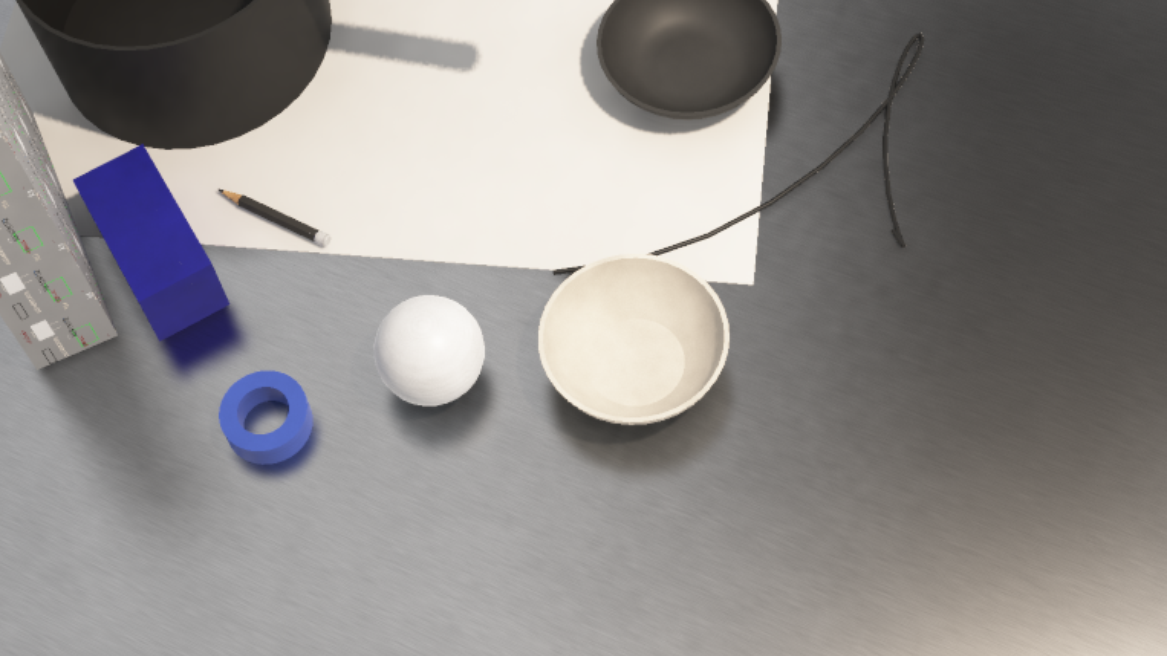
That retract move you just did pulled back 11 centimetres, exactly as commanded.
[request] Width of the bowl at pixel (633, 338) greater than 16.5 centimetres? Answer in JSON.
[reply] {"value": false}
